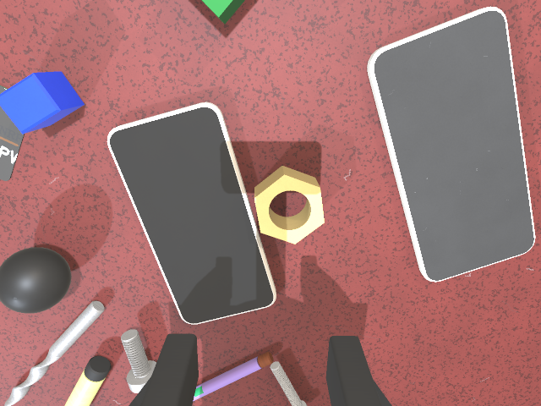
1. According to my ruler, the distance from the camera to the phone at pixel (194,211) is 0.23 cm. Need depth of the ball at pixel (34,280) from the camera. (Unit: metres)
around 0.215 meters
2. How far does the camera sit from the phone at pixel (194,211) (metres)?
About 0.233 meters, going by the photo. Is 0.23 cm a typo?
